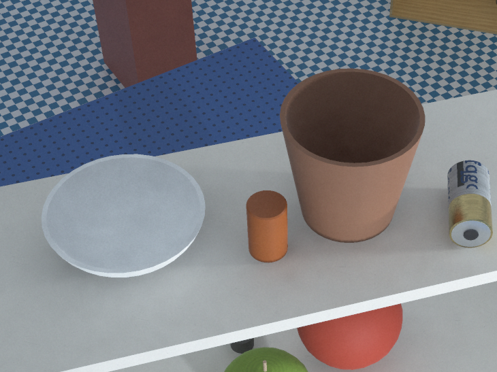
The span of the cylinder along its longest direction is 4.3 cm.
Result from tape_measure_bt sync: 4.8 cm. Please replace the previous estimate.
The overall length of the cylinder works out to 4.8 cm.
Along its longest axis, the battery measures 6.1 cm.
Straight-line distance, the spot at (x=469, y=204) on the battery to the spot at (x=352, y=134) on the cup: 9.6 cm.
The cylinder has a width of 2.5 cm.
